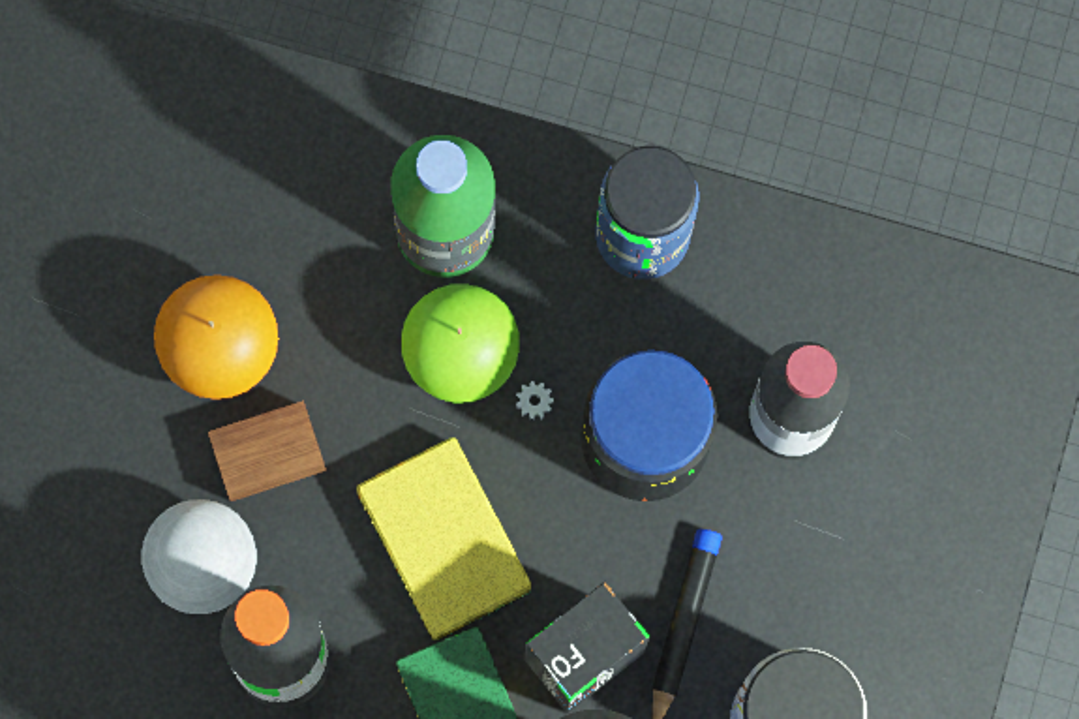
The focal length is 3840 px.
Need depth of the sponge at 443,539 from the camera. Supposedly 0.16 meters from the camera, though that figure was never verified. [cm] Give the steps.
True span ≈ 7.0 cm
Edges: (395, 564), (493, 513)
Apparent span = √((493 - 395)² + (564 - 513)²) = 110 px
Distance from the camera = focal length · true span / apparent span = 3840 · 7.0 / 110 = 244.4 cm
